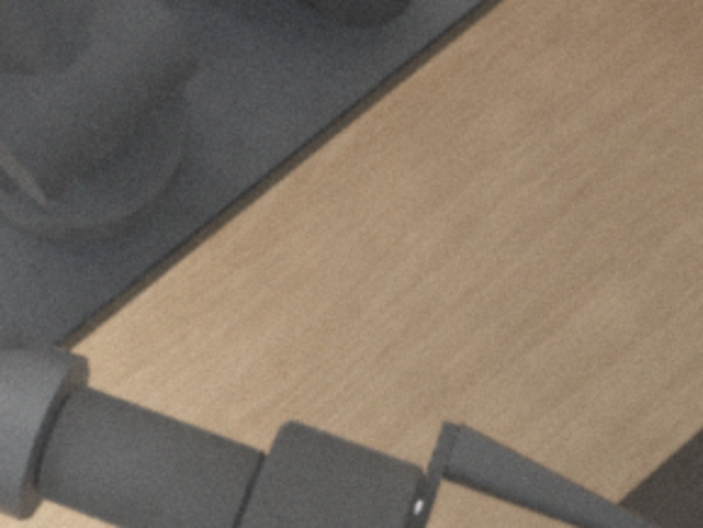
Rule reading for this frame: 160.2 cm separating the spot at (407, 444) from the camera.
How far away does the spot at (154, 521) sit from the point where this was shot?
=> 50.3 cm.
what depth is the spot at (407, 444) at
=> 160.2 cm.
